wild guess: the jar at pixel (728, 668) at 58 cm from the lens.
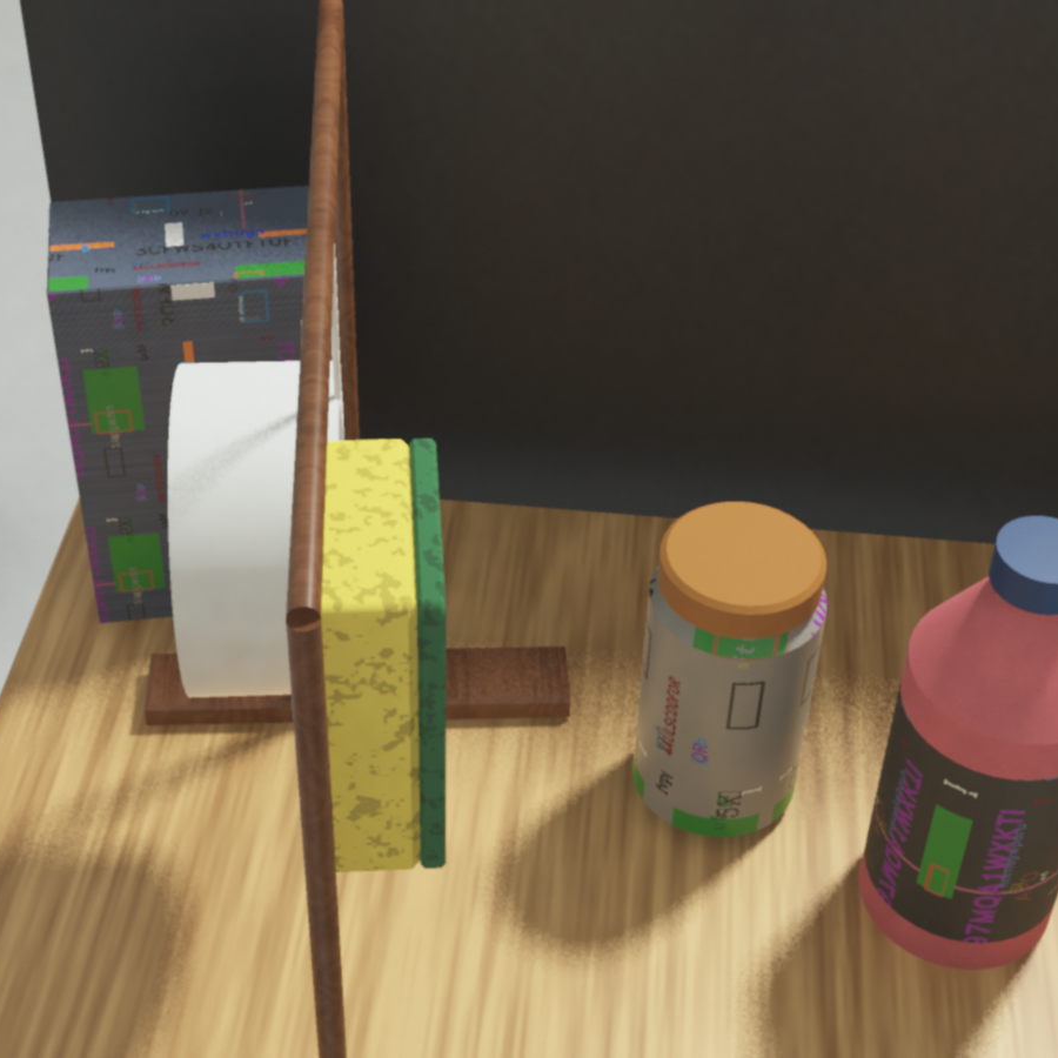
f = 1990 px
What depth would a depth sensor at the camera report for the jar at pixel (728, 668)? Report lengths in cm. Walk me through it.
Actual span ≈ 5.8 cm
Edge pixels: (643, 660), (814, 678)
Apparent span = √((814 − 643)² + (678 − 660)²) = 172 px
Depth = focal length × actual span ÷ apparent span = 1990 × 5.8 ÷ 172 = 67.1 cm
